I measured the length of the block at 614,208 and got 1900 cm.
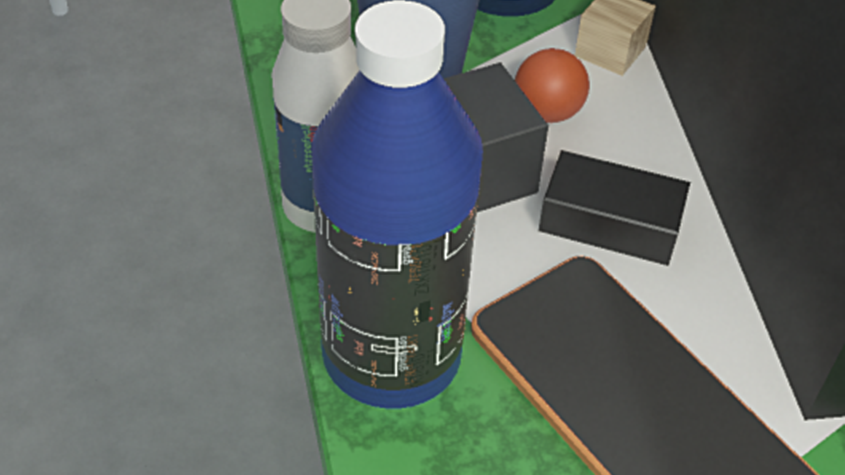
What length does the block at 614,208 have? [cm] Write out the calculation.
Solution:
1900 cm can't be right, so I'll go by the picture.
Depth ≈ 55.4 cm
Edges: (547, 191), (680, 224)
Size in the image = √((680 - 547)² + (224 - 191)²) = 137 px
Focal length ≈ 1160 px
True size = depth × size in the image / focal length = 55.4 × 137 / 1160 = 6.5 cm
